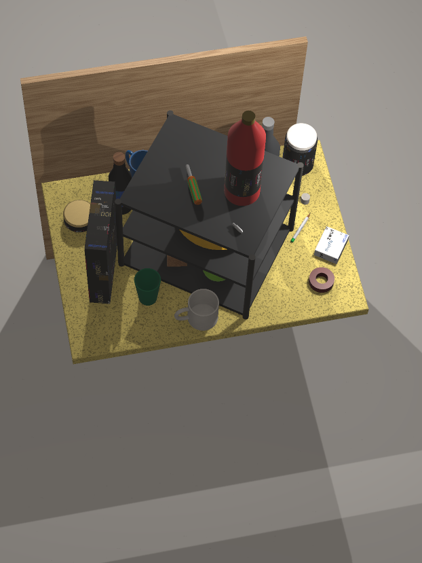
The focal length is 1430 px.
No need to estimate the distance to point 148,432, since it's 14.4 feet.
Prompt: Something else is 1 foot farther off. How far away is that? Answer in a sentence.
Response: It works out to 15.4 feet.

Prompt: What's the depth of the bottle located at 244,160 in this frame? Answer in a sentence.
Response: Relative to the camera, the bottle located at 244,160 sits at a depth of 10.8 feet.

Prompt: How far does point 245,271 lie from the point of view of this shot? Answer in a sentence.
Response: Point 245,271 sits 11.6 feet from the camera.

